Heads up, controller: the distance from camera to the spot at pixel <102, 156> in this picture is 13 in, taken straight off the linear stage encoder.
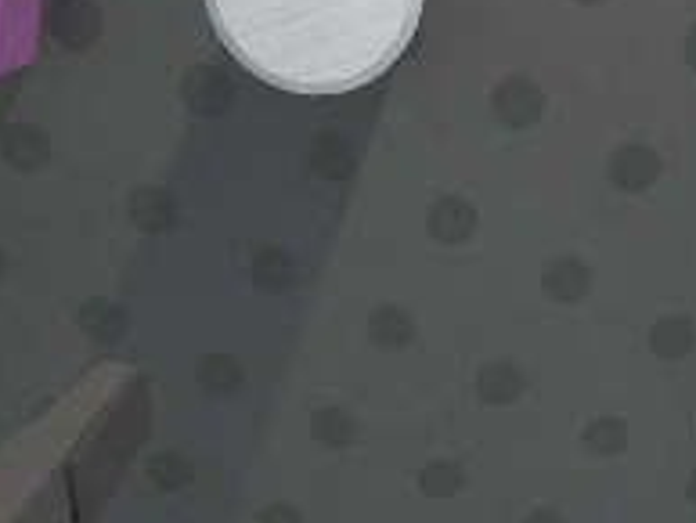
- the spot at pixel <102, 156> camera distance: 13 in
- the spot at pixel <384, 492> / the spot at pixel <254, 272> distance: 4 in
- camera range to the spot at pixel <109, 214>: 13 in
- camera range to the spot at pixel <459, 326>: 13 in
